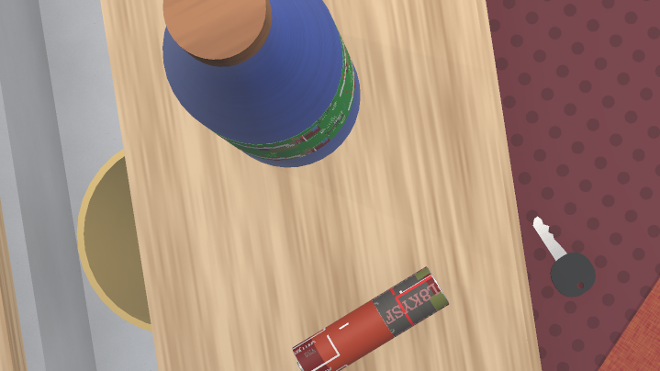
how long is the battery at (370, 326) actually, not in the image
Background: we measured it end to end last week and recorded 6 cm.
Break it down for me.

True span ≈ 6.0 cm (your figure)
There's nothing to calculate: the length is 6.0 cm.
